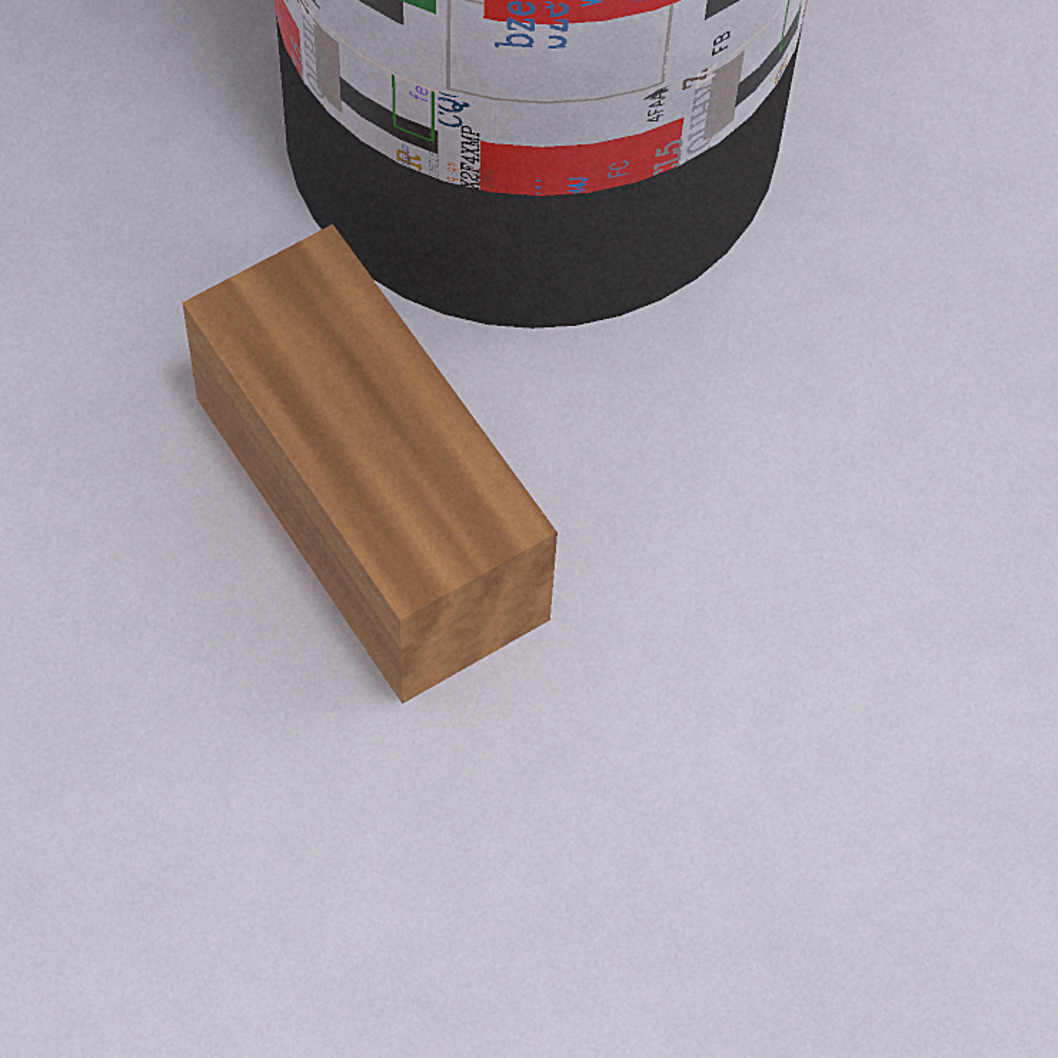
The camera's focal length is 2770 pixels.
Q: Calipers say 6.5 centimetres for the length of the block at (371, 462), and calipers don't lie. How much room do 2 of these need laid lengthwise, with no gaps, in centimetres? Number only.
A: 13
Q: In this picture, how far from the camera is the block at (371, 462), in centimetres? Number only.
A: 38
